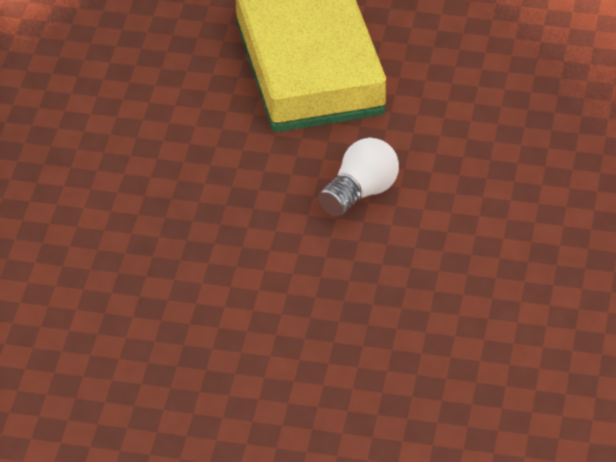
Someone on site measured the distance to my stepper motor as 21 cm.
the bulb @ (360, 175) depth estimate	135 cm
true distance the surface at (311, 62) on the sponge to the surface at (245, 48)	6 cm
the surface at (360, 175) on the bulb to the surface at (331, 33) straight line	11 cm
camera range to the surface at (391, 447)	125 cm
